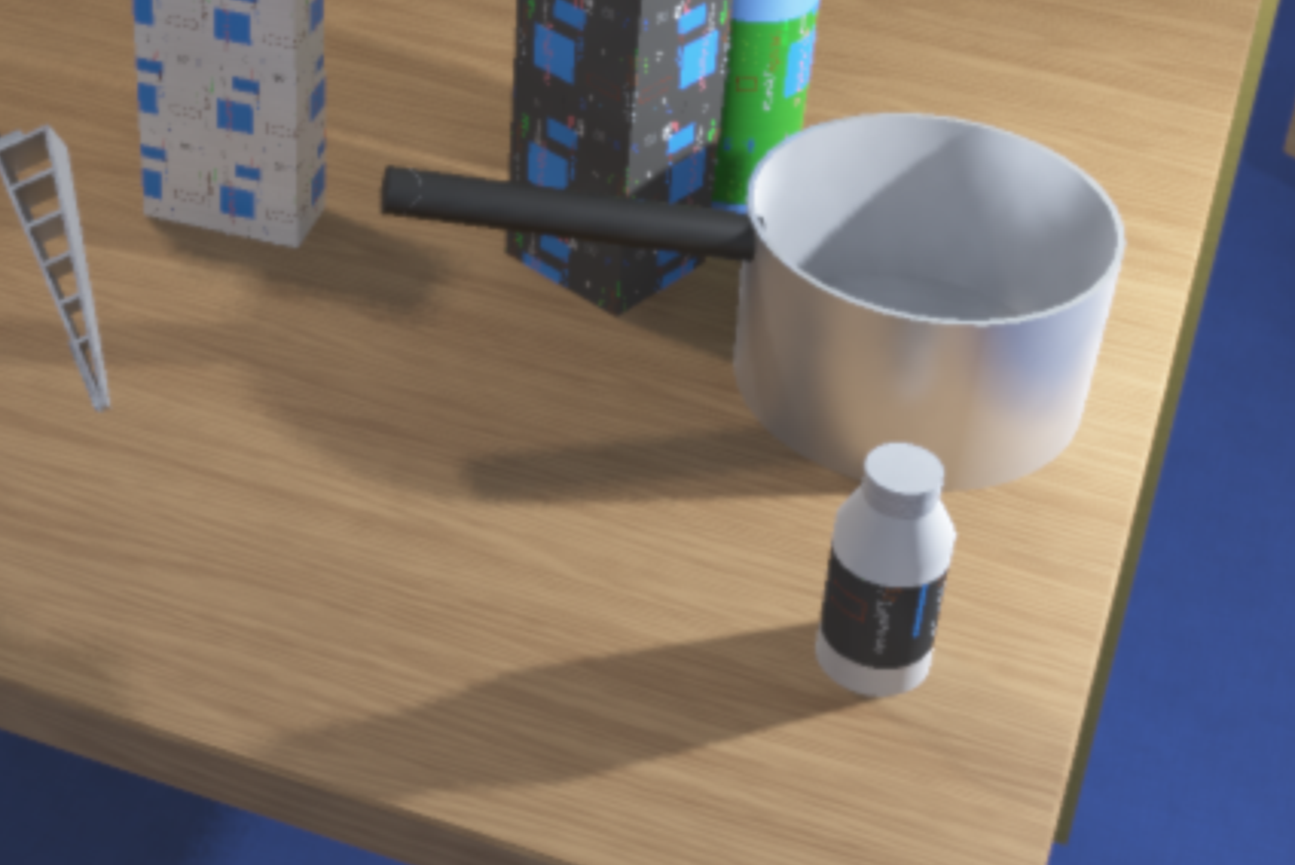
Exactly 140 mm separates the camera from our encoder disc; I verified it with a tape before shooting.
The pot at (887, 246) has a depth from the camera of 1196 mm.
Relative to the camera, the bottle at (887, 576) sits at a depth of 931 mm.
